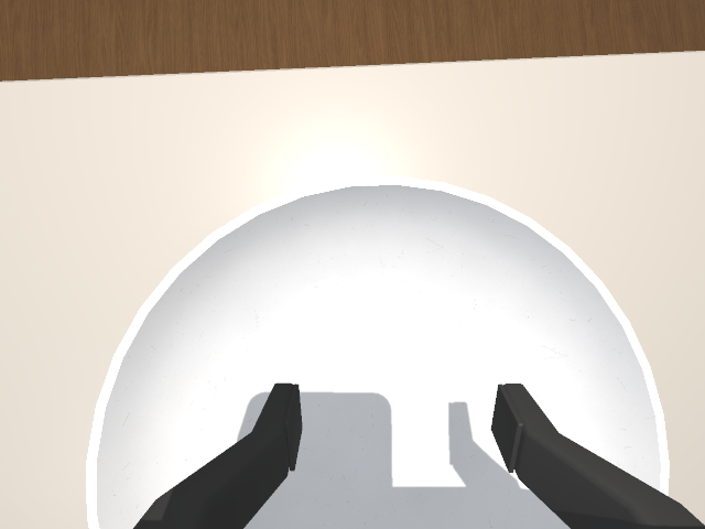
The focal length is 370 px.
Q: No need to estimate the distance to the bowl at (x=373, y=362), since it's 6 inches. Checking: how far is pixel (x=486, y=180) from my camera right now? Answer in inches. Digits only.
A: 6
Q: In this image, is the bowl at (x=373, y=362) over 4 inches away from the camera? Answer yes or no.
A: yes
